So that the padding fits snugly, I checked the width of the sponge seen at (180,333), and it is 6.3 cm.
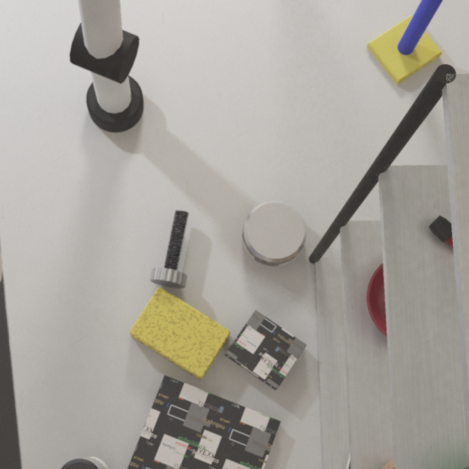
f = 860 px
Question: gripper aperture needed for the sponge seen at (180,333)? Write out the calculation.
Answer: True size ≈ 6.3 cm (given)
Answer: 6.3 cm
